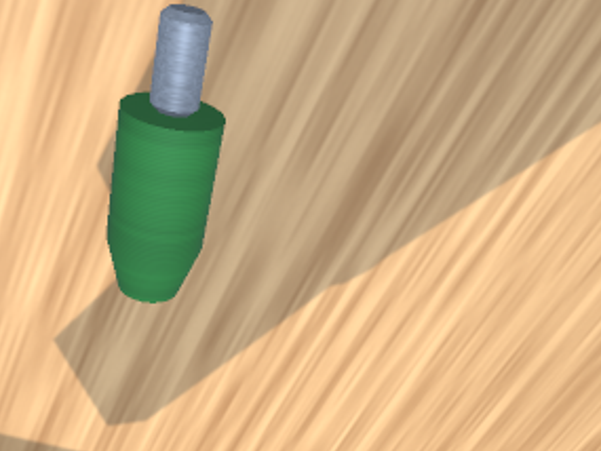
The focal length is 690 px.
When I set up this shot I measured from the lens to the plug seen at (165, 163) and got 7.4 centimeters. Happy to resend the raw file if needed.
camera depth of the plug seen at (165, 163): 7.4 centimeters.
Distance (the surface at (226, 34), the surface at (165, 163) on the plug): 1.8 centimeters.
